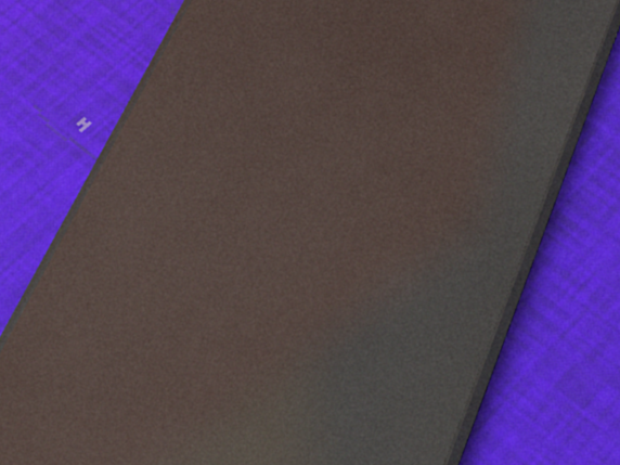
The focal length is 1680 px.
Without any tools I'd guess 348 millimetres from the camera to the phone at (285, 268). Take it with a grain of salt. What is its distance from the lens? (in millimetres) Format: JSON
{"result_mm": 277}
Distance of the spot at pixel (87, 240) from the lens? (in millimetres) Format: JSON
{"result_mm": 279}
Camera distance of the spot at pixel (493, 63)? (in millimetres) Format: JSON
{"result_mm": 300}
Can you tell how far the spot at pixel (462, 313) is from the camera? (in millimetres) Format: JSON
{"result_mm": 273}
